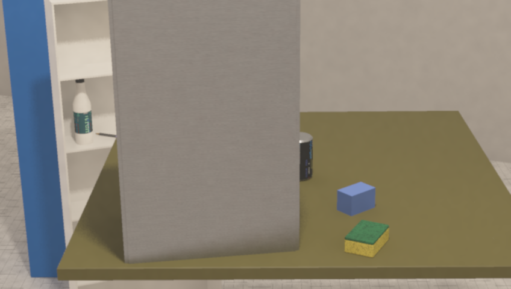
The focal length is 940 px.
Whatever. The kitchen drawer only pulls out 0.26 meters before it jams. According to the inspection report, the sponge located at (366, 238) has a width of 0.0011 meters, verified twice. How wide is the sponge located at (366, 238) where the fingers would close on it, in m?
That 0.0011 meters doesn't fit this picture. I'd estimate 0.09 meters.
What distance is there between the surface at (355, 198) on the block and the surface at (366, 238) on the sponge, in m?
0.2 meters
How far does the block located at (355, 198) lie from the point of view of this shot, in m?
2.18 meters
